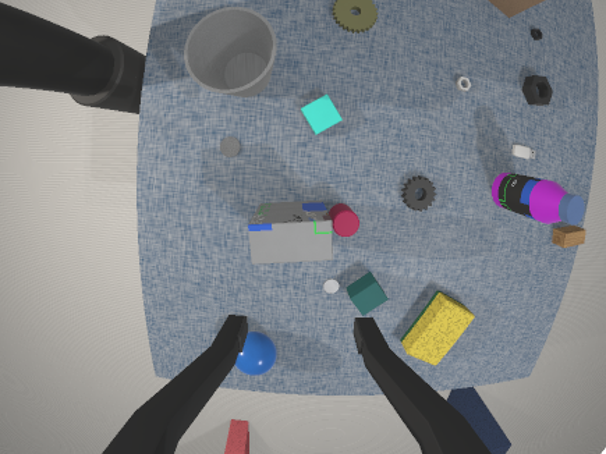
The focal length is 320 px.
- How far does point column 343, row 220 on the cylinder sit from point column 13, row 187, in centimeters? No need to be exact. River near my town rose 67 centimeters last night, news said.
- Roughly 174 centimeters in a straight line.
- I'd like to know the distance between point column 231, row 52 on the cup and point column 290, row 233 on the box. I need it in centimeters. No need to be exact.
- Straight line: 20 centimeters.
